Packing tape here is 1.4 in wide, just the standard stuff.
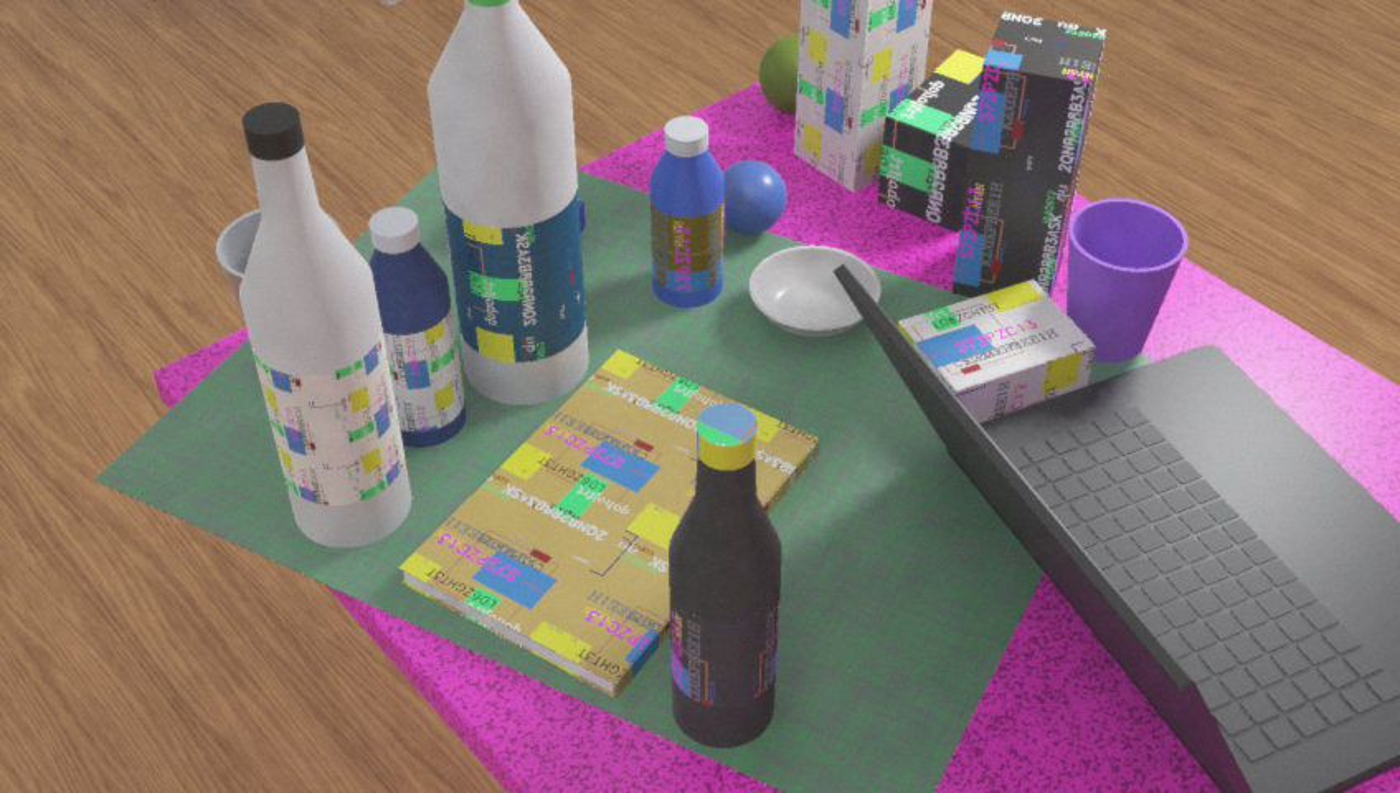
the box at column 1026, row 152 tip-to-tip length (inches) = 7.7
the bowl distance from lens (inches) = 48.9
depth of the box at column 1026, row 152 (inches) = 44.9
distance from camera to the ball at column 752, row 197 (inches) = 49.4
